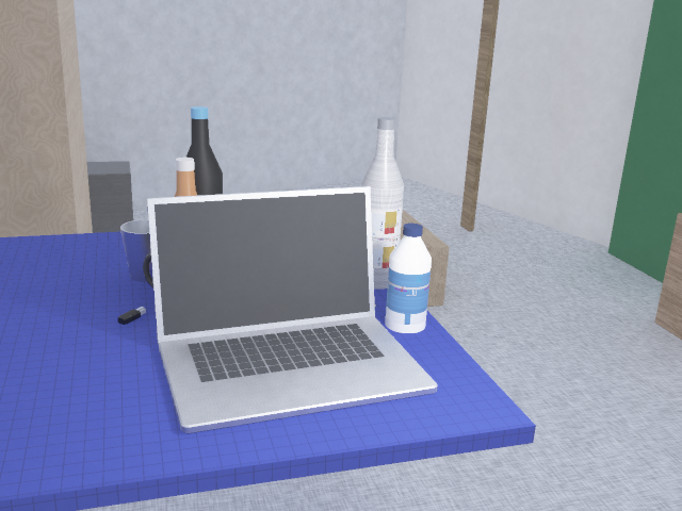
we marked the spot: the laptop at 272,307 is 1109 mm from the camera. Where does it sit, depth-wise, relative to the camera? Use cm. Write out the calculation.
Distance from the camera: about 110.9 cm (from the question)
There's nothing to calculate: the depth is 110.9 cm.
